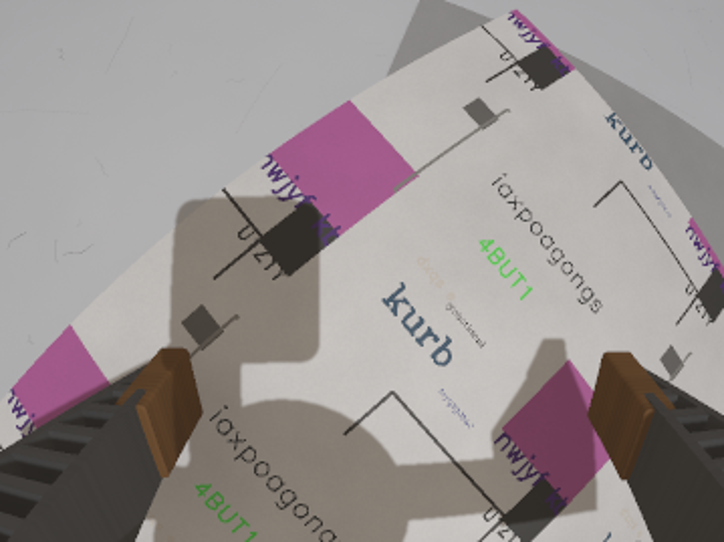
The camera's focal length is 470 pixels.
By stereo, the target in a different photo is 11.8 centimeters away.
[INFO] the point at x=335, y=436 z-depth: 11.8 centimeters
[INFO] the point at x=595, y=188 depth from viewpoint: 14.1 centimeters
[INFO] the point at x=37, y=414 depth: 11.1 centimeters
